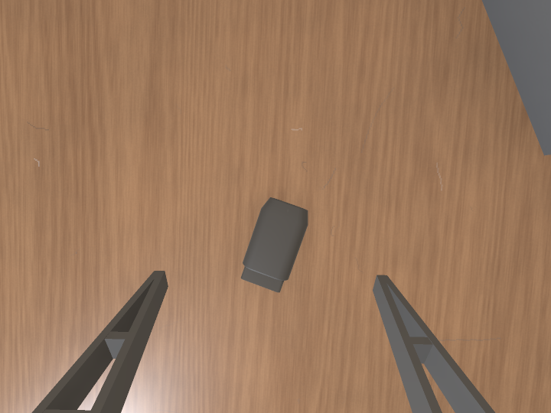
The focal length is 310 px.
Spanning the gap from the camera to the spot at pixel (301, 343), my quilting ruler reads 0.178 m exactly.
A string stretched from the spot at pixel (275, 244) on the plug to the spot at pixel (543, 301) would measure 0.145 m.
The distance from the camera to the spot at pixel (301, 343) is 0.178 m.
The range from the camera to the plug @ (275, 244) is 0.162 m.
